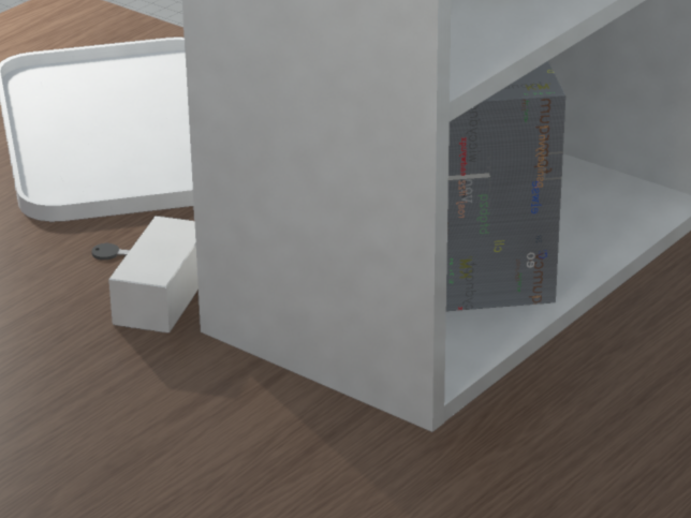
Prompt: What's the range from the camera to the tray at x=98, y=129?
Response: Along the camera's viewing axis, the tray at x=98, y=129 is 1.78 m out.

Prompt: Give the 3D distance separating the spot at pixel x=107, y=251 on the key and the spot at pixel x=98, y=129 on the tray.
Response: The Euclidean distance from the spot at pixel x=107, y=251 on the key to the spot at pixel x=98, y=129 on the tray measures 0.21 m.

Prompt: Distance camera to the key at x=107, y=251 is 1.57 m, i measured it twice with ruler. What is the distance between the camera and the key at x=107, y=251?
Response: The depth of the key at x=107, y=251 is 1.57 m.

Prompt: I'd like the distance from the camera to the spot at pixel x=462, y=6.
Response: The z-distance from the camera to the spot at pixel x=462, y=6 is 1.38 m.

